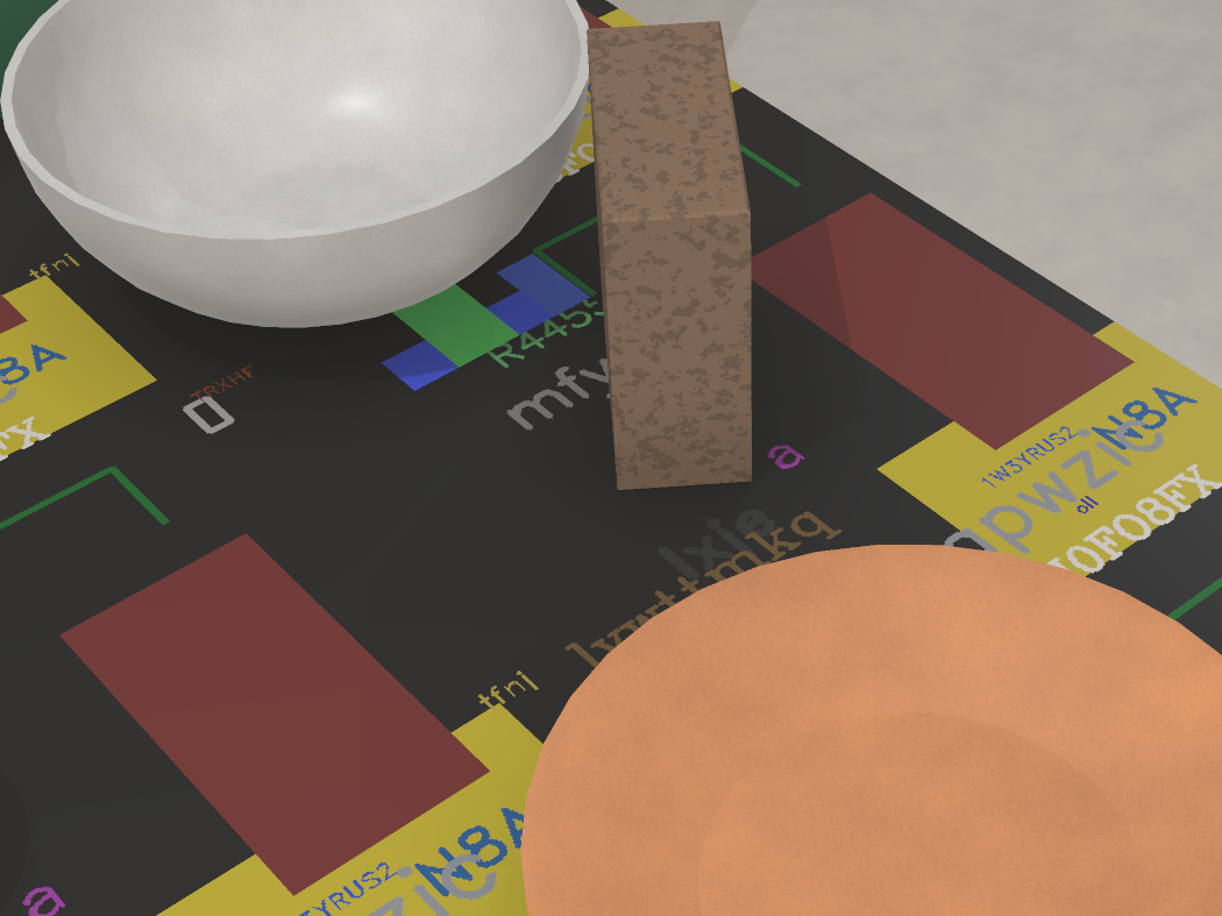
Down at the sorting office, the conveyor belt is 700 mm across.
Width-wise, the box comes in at 36 mm.
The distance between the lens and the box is 567 mm.
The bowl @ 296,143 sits 727 mm from the camera.
